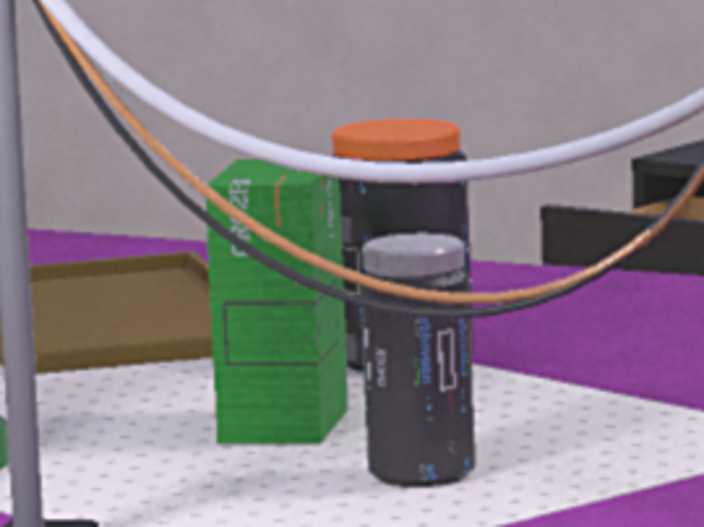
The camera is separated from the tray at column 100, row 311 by 3.17 meters.
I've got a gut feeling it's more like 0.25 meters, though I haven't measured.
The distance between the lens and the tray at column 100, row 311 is 3.17 meters.
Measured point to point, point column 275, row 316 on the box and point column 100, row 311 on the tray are 0.43 meters apart.
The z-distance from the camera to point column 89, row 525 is 2.55 meters.
